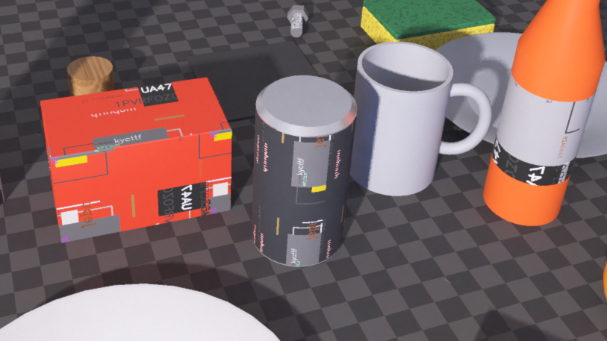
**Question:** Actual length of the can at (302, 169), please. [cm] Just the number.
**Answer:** 13.2

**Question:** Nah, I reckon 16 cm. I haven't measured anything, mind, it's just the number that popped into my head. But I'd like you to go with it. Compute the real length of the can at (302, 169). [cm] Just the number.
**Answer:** 13.2

